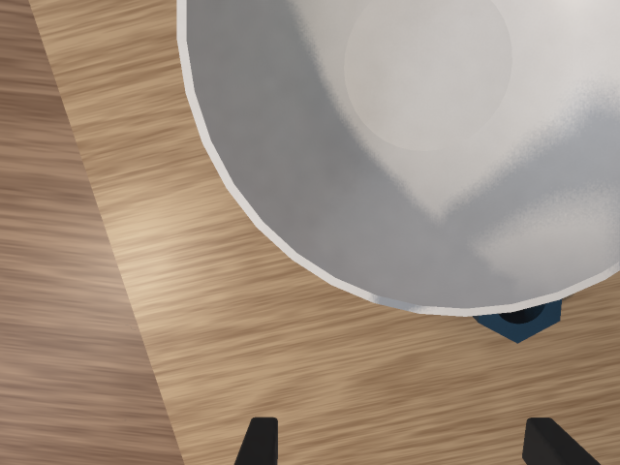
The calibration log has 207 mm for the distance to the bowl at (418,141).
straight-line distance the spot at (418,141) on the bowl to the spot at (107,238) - 163 mm
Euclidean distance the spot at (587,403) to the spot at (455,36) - 204 mm
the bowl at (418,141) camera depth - 207 mm
